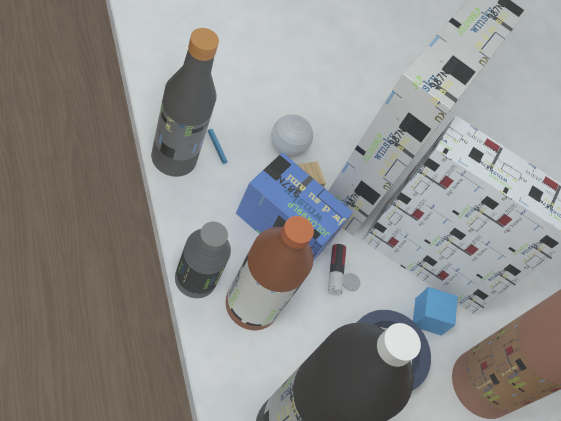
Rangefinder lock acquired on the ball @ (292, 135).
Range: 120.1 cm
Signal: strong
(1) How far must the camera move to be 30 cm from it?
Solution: 90.1 cm
